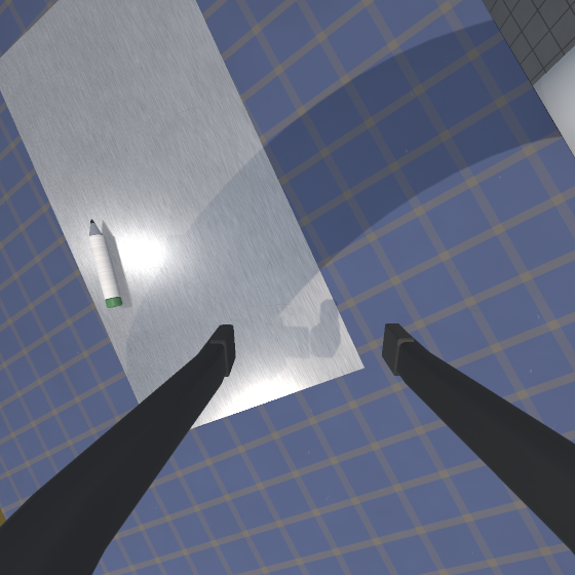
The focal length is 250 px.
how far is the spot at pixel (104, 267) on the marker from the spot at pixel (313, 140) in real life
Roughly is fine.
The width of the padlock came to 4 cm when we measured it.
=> approximately 22 cm
